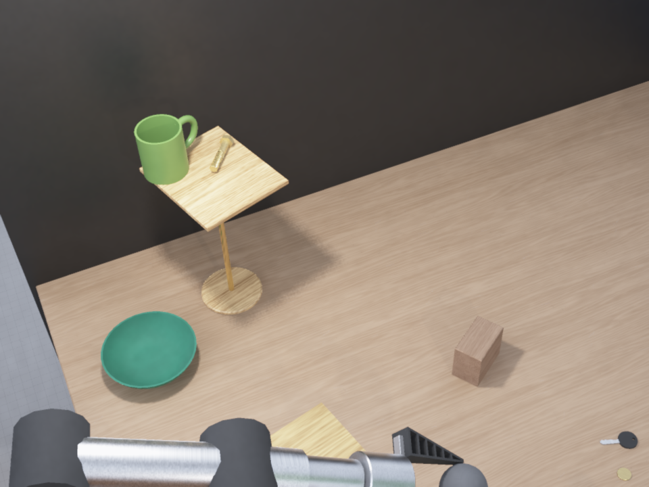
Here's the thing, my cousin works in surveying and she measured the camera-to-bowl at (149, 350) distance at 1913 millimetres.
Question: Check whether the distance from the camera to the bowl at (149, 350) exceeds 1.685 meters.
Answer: Yes

